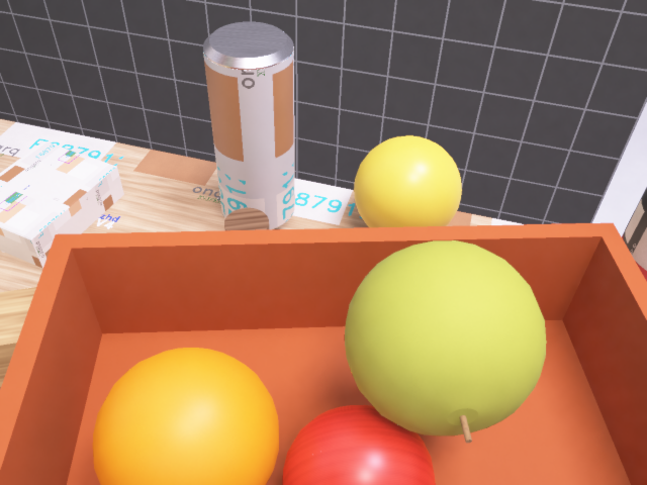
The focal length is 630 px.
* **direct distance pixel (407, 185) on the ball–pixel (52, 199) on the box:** 23.7 centimetres
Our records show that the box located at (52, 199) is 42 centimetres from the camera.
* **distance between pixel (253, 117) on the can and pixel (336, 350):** 14.6 centimetres
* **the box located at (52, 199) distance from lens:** 42 centimetres
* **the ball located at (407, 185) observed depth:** 38.8 centimetres
